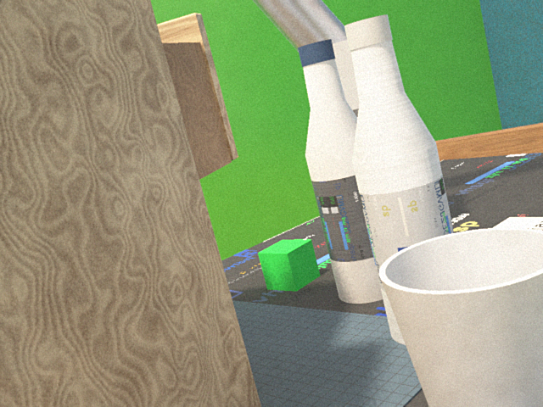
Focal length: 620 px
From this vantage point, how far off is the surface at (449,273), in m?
0.35
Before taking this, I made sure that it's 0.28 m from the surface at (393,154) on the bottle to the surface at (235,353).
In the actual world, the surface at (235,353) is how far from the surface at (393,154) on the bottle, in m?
0.28
